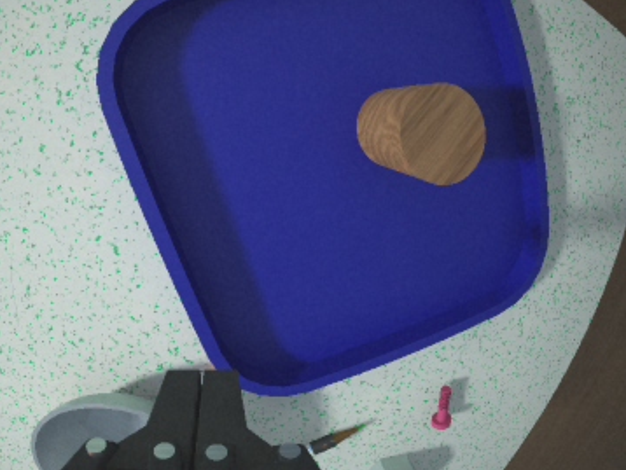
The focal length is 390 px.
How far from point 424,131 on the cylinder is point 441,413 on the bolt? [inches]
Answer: approximately 8 inches
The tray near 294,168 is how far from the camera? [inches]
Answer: approximately 7 inches
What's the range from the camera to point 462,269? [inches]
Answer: approximately 9 inches
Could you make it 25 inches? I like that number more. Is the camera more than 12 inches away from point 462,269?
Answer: no
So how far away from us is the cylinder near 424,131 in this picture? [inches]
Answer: approximately 6 inches
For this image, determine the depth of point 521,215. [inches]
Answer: approximately 9 inches
